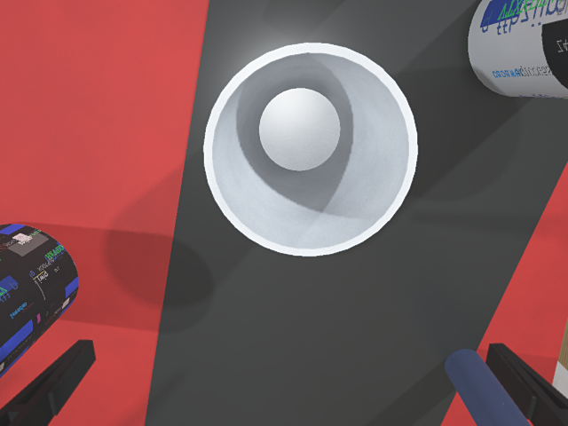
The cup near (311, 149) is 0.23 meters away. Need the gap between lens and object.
0.23 meters
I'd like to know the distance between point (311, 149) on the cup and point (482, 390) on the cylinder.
approximately 0.193 meters
